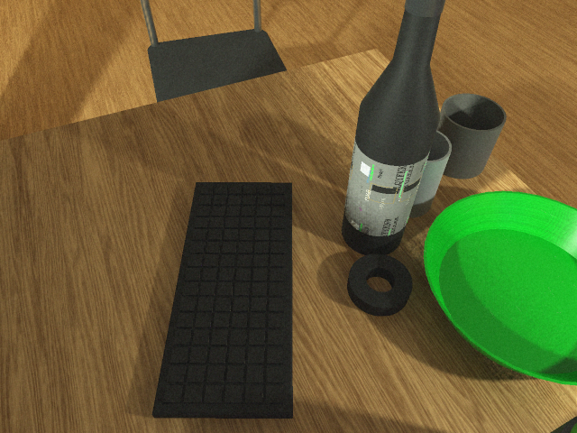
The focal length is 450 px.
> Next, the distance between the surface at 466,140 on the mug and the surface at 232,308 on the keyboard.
about 0.365 meters
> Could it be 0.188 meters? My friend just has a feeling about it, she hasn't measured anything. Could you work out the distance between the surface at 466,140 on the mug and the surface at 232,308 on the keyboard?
about 0.365 meters
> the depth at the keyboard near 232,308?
about 0.487 meters
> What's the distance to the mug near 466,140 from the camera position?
about 0.585 meters
